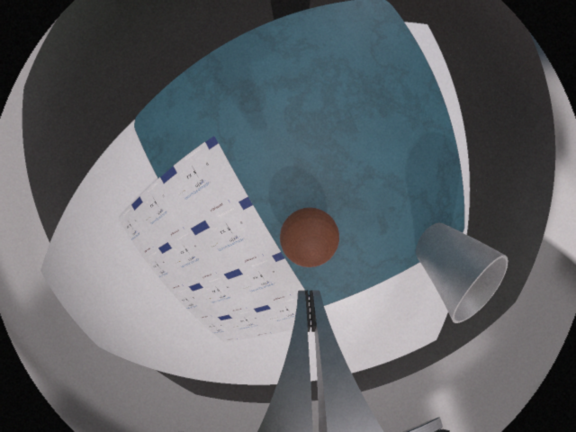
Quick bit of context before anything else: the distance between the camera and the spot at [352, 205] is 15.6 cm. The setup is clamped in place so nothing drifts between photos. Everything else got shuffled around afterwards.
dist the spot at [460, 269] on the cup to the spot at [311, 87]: 18.3 cm
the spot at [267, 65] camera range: 11.4 cm
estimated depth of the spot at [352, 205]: 15.6 cm
